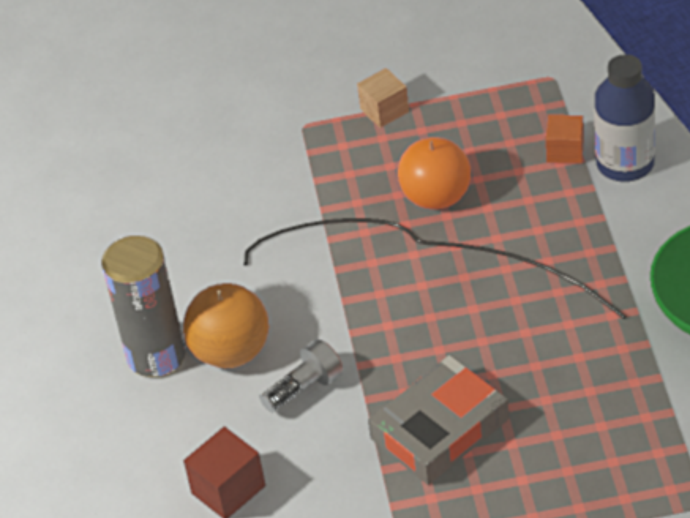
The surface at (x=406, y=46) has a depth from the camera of 224 centimeters.
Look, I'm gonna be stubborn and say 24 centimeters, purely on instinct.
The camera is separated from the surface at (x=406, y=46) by 224 centimeters.
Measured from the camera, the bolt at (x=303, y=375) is 194 centimeters away.
